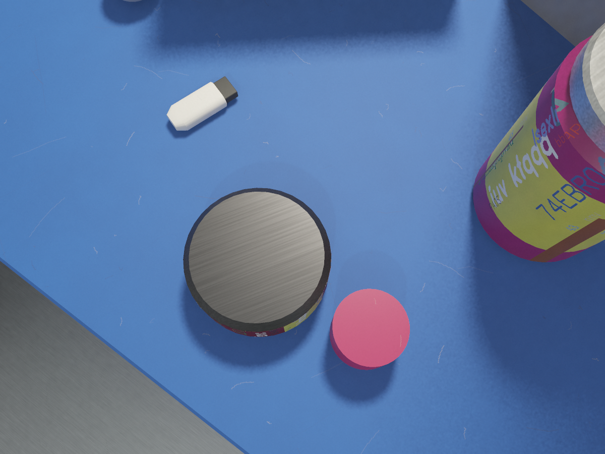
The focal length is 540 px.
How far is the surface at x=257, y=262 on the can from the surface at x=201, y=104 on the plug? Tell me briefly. The distance is about 12.4 centimeters.
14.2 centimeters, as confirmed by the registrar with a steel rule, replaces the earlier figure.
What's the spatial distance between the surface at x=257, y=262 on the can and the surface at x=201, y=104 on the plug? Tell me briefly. 14.2 centimeters
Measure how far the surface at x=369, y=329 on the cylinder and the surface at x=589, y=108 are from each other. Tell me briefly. It comes to 17.5 centimeters.
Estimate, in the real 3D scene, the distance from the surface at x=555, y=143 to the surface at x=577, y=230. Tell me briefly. Straight line: 7 centimeters.
